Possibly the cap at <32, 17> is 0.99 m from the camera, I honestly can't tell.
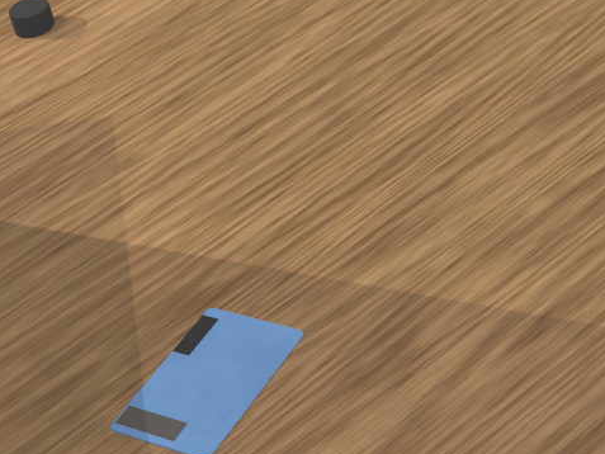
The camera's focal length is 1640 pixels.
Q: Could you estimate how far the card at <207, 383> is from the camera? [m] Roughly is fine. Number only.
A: 0.74
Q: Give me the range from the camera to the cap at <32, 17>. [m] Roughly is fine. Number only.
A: 1.01
